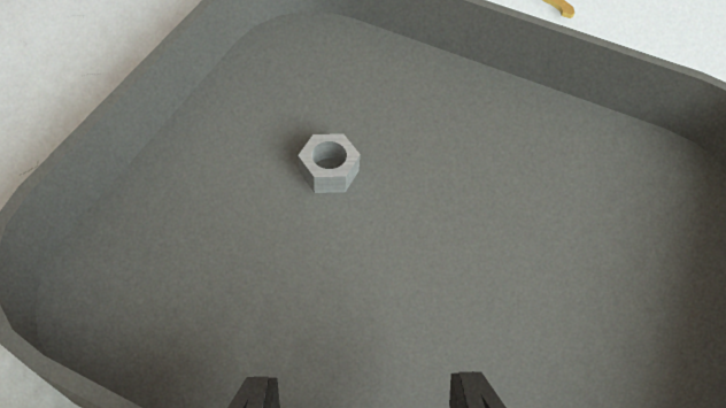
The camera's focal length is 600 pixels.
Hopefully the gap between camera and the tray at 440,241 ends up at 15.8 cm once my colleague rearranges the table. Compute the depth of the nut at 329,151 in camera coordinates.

18.5 cm

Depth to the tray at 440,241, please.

17.3 cm

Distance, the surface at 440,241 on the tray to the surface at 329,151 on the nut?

4.4 cm

